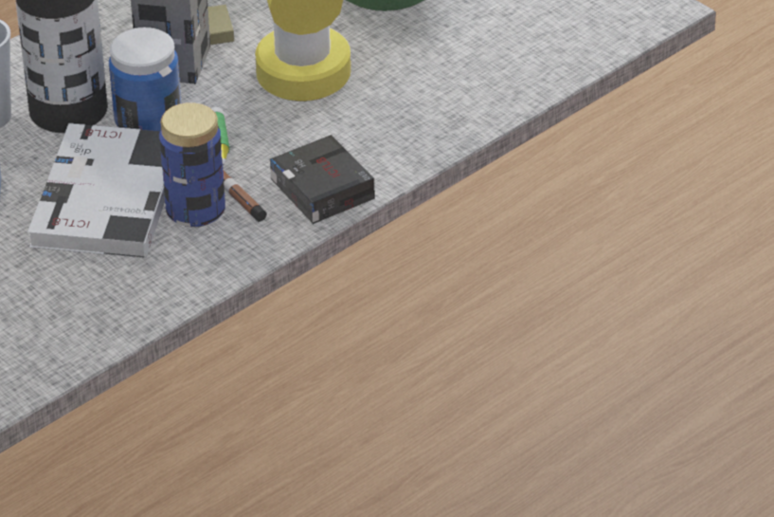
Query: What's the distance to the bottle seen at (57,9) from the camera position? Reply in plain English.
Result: The camera is separated from the bottle seen at (57,9) by 301 centimeters.
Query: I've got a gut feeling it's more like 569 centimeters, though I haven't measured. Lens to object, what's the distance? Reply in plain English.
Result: The depth of the bottle seen at (57,9) is 301 centimeters.
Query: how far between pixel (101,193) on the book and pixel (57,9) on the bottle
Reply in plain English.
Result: The direct distance between pixel (101,193) on the book and pixel (57,9) on the bottle works out to 20 centimeters.
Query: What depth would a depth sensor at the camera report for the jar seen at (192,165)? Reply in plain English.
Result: Measured from the camera, the jar seen at (192,165) is 292 centimeters away.
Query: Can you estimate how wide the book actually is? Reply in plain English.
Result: For the book, the width is 13 centimeters.
